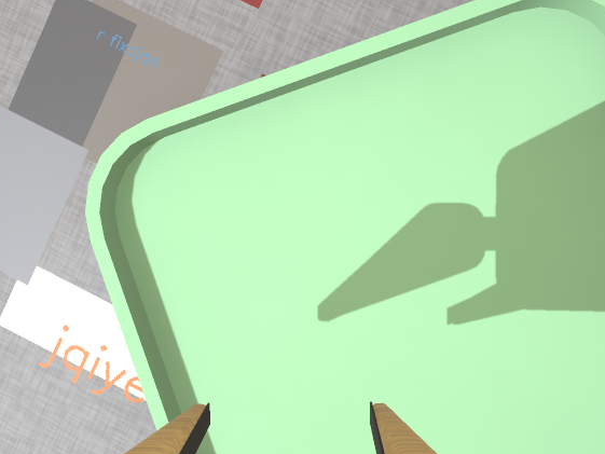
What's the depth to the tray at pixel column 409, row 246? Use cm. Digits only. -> 15.6
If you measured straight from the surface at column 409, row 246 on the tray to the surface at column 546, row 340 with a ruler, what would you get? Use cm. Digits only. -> 6.4
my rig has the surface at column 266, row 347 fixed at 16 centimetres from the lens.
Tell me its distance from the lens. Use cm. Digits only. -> 16
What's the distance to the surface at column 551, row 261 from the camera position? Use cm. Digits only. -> 14.7
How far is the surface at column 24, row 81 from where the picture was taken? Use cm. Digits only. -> 16.5
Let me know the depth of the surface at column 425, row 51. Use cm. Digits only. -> 14.6
